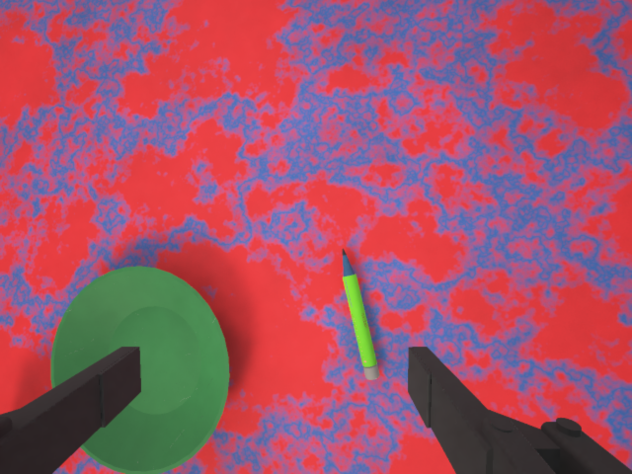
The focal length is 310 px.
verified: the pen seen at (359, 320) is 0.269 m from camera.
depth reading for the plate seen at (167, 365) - 0.308 m.
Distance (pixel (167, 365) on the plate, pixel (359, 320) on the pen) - 0.199 m.
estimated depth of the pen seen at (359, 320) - 0.269 m.
